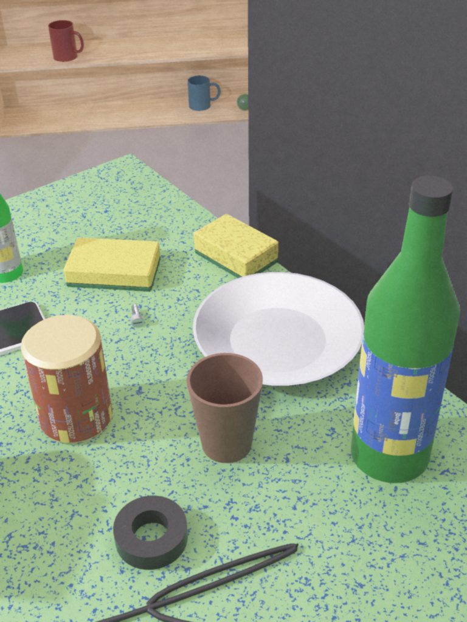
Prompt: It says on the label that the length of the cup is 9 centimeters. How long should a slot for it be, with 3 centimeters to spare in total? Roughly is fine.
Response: 12 centimeters

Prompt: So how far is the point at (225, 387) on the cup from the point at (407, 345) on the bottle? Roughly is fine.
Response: 18 centimeters

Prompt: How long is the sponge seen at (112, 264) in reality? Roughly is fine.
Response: 9 centimeters

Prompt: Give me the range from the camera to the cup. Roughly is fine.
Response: 71 centimeters

